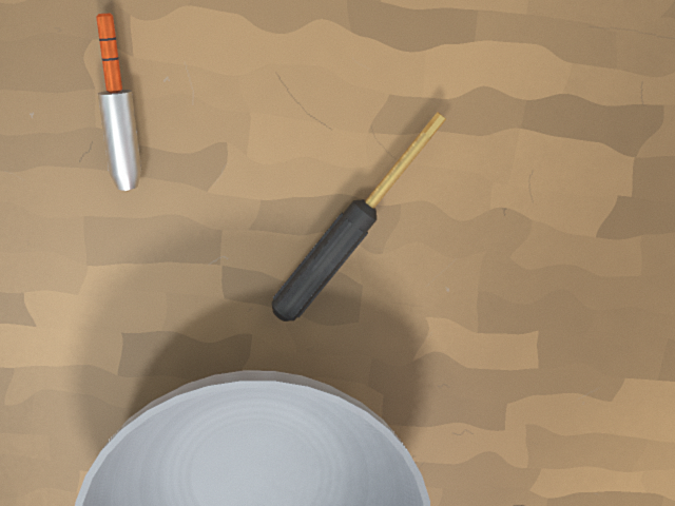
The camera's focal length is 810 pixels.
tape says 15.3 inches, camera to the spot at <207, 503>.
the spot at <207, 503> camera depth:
15.3 inches.
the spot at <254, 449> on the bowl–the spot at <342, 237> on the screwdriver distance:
4.5 inches.
